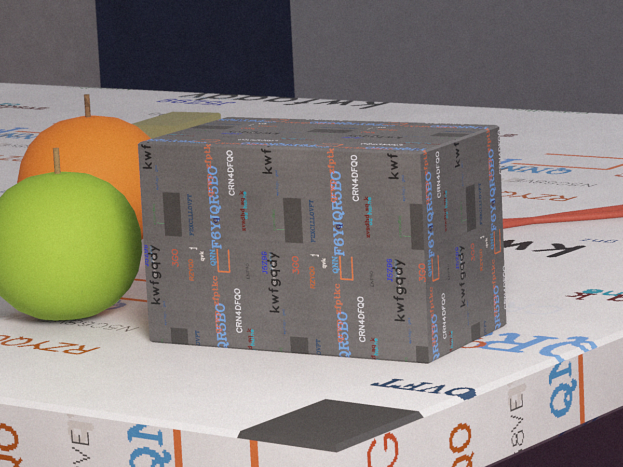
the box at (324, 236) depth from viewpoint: 100 centimeters
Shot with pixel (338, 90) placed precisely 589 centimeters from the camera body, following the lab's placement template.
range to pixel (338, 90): 589 centimeters
